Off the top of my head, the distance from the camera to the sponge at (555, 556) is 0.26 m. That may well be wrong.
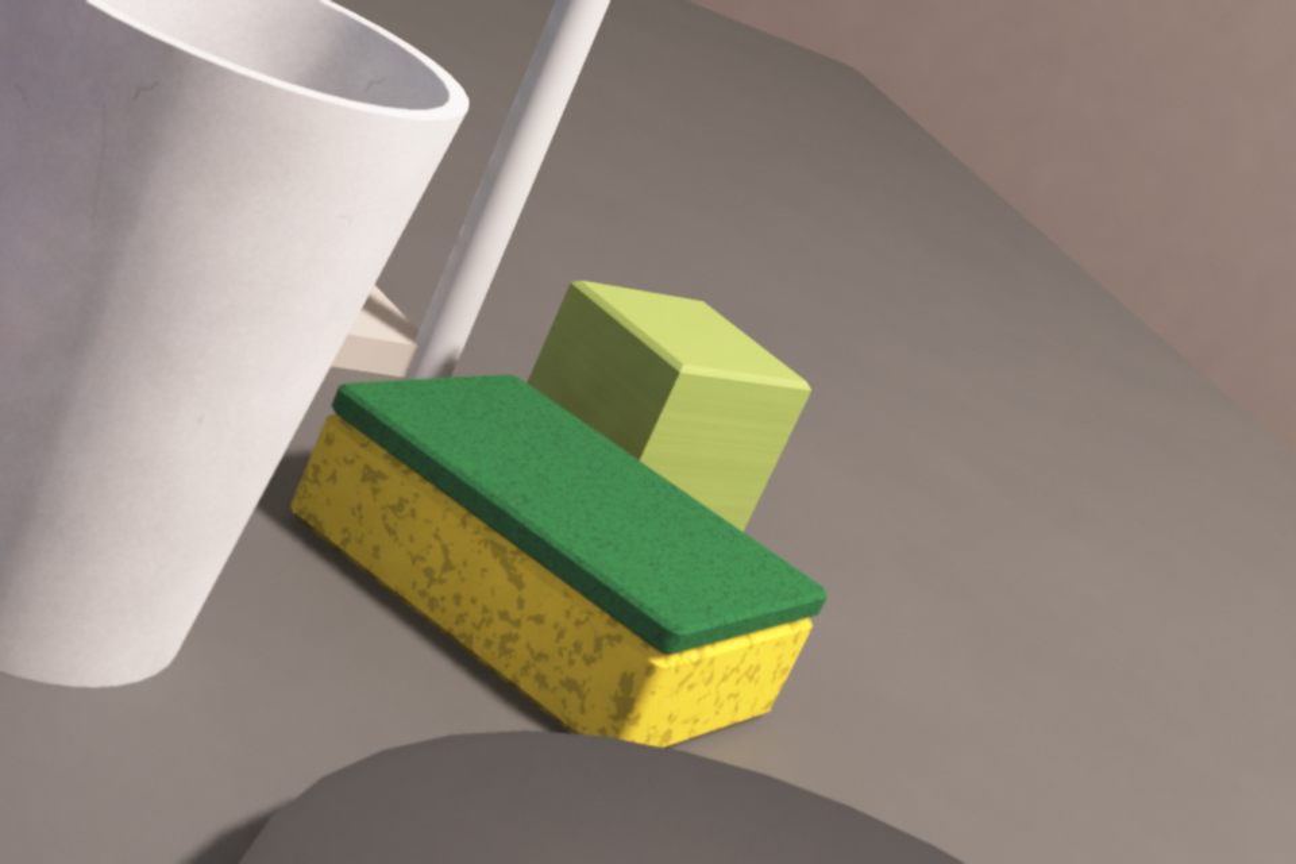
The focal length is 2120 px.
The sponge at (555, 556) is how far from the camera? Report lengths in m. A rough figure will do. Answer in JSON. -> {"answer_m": 0.39}
